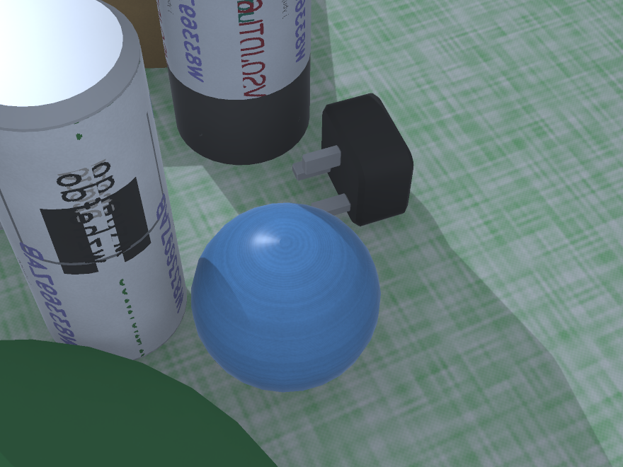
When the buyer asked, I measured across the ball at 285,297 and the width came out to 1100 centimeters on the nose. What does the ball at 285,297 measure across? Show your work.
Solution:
1100 centimeters can't be right, so I'll go by the picture.
Distance: about 30.6 cm
Endpoints: (218, 364), (352, 230)
Size in pixels = sqrt((352 - 218)^2 + (364 - 230)^2) = 190 px
Focal length: about 920 px
True size = distance * size in pixels / focal length = 30.6 * 190 / 920 = 6.3 cm
